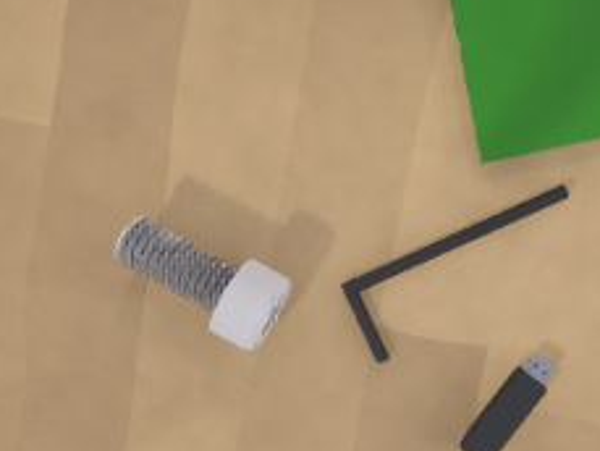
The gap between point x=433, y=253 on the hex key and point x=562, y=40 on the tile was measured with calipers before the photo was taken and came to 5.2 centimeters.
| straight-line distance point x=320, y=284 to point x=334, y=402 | 2.8 centimeters. |
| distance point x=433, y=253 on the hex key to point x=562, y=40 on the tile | 5.2 centimeters. |
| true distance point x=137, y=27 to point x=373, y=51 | 5.2 centimeters. |
